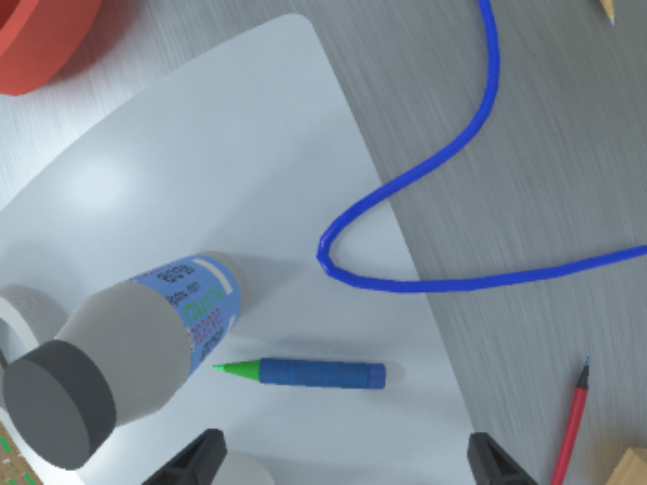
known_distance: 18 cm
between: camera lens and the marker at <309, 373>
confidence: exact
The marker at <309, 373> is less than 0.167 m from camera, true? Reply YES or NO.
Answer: NO
